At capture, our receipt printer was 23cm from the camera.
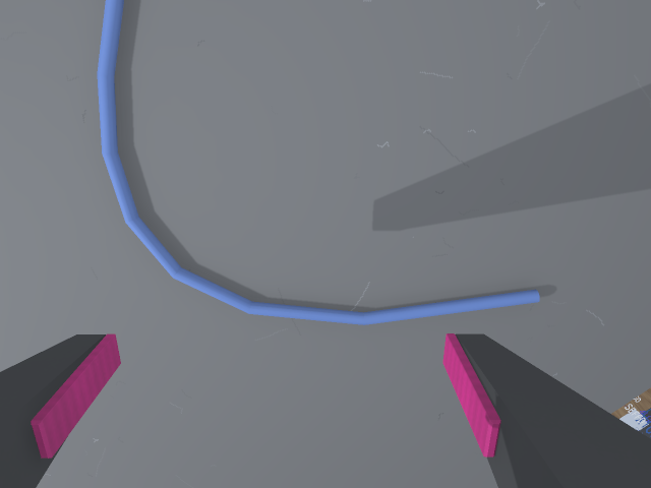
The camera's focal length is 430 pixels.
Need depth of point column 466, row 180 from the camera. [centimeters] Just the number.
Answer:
13.7
